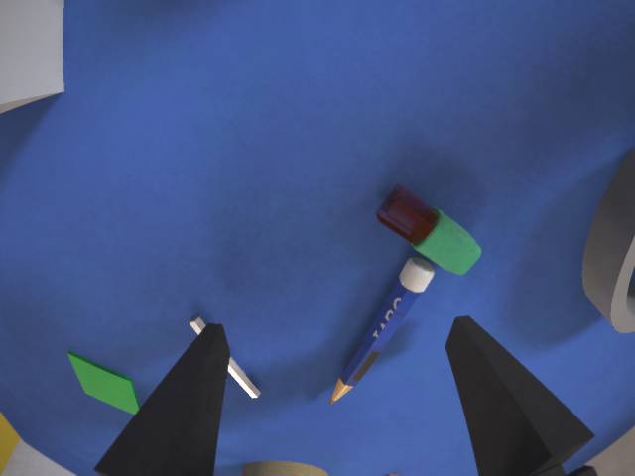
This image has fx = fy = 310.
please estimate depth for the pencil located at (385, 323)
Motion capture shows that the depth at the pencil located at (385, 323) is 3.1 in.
You said it's 3.1 in.

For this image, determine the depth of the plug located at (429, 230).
Depth: 2.5 in.

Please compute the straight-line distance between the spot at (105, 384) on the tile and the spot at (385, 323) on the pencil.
Straight line: 5.1 in.

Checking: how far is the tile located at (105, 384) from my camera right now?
4.4 in.

